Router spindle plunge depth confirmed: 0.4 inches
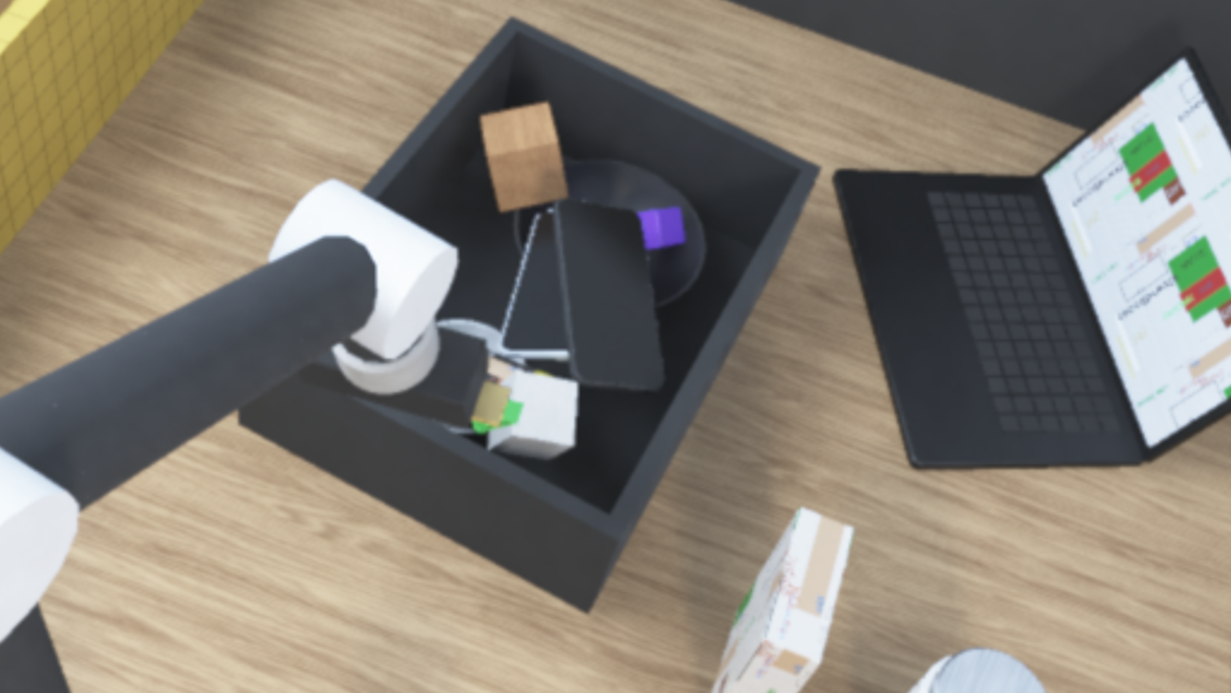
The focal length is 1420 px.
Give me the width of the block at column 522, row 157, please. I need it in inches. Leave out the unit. 2.2
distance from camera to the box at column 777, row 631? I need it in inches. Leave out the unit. 34.4
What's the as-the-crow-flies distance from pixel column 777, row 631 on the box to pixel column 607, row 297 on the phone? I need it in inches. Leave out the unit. 12.1
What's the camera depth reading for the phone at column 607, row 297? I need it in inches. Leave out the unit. 42.7
